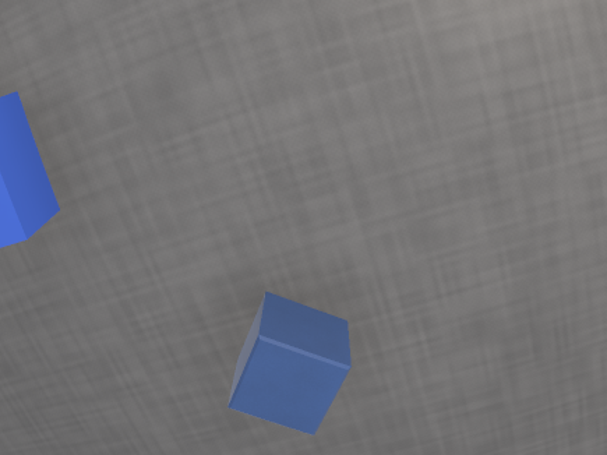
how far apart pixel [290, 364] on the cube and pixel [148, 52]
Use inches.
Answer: Approx. 5.7 inches.
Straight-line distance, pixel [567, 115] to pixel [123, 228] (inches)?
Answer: Approx. 8.2 inches.
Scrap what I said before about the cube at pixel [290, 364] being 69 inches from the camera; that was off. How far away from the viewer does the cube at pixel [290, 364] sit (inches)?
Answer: Approx. 9.7 inches.
